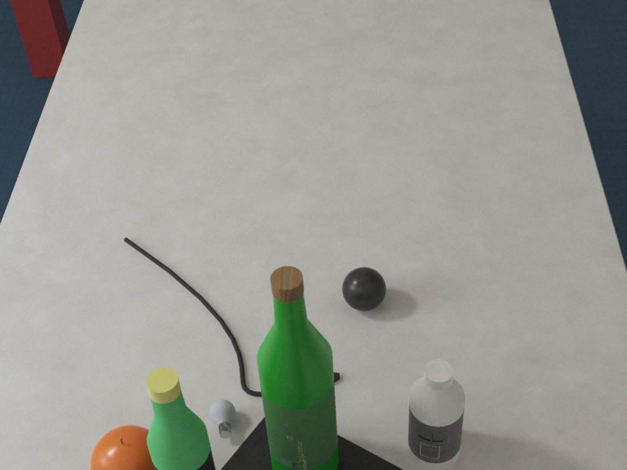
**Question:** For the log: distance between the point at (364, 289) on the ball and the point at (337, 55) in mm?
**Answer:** 597 mm

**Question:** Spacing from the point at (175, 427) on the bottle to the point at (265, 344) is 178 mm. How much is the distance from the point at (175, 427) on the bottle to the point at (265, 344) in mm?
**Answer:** 178 mm

